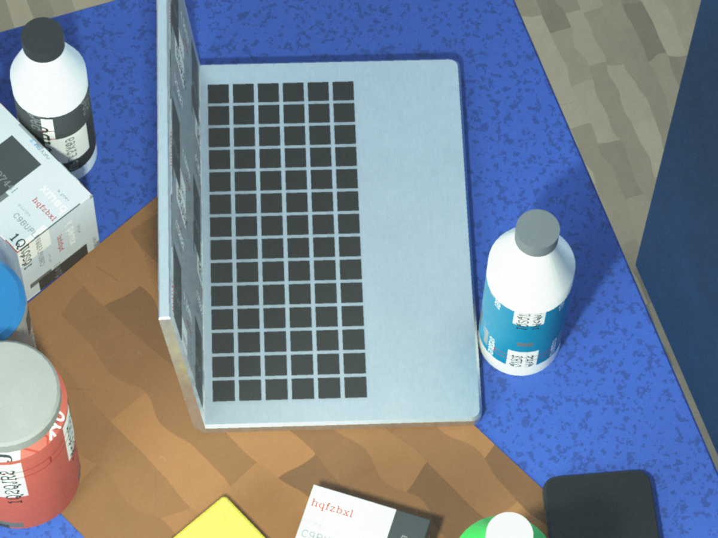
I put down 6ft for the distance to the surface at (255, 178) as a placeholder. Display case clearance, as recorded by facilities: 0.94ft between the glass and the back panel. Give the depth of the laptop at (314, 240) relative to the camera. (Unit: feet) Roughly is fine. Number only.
7
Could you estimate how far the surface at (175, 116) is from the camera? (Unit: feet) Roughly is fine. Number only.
6
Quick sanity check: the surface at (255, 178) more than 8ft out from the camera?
no
